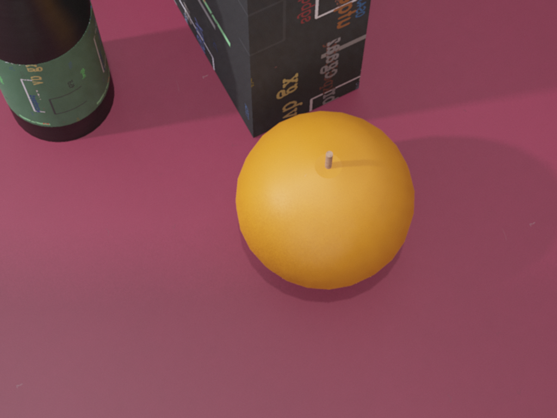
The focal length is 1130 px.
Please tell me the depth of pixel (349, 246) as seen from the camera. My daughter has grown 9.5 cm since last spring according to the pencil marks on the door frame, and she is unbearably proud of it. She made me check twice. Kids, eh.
about 41 cm

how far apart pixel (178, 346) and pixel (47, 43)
about 12.9 cm

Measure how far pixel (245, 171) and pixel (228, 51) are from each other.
about 5.5 cm

